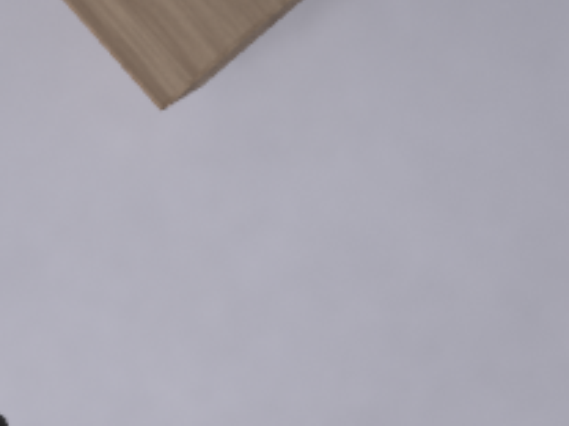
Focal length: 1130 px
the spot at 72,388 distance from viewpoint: 278 millimetres.
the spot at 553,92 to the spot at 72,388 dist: 134 millimetres.
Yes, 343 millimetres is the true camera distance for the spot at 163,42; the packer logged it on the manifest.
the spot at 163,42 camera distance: 343 millimetres.
